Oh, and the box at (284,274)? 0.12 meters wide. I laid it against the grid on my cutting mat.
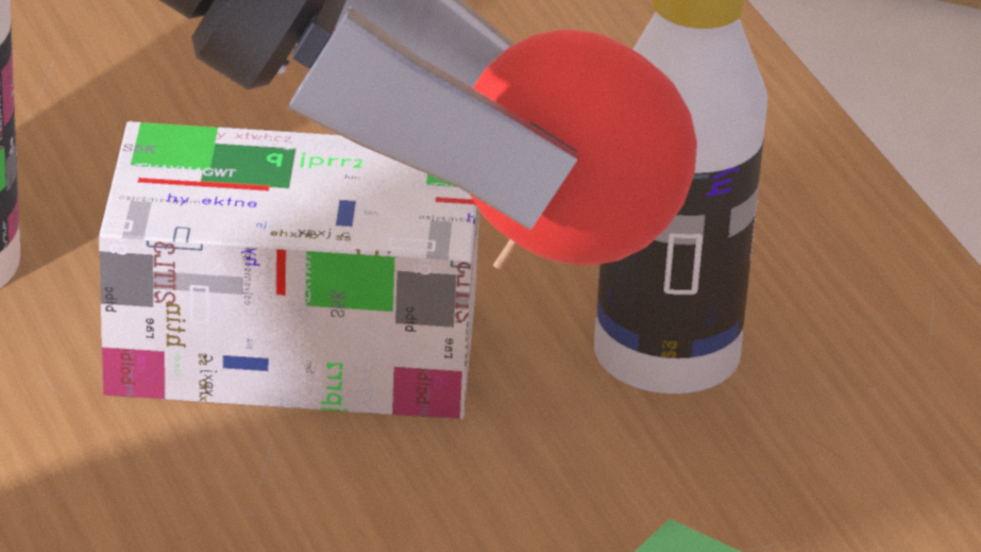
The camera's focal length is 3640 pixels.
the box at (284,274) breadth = 0.12 meters.
